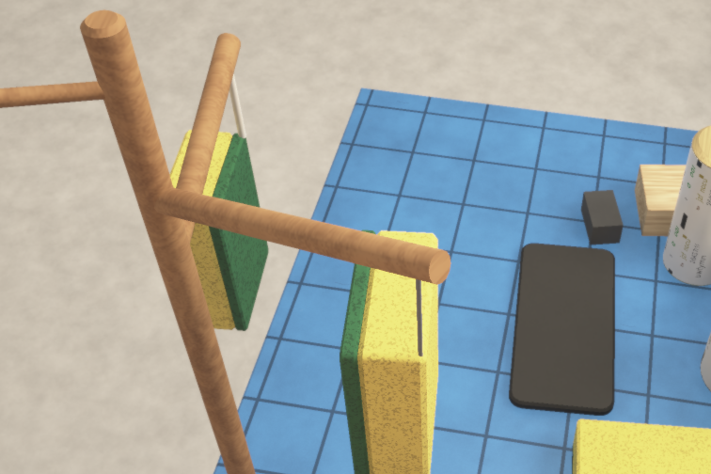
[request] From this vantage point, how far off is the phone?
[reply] roughly 0.768 m
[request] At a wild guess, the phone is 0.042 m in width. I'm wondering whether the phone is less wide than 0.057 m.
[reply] no
